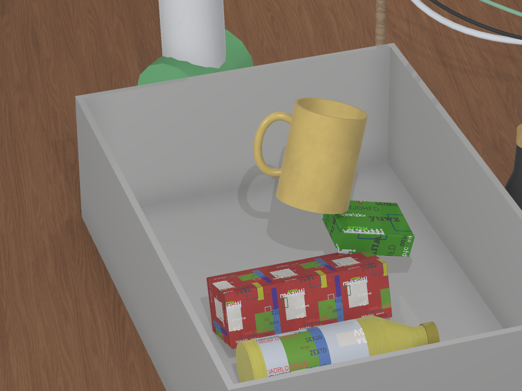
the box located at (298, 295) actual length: 0.7 feet
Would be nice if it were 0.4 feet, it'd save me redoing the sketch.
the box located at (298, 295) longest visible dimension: 0.7 feet
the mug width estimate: 0.4 feet
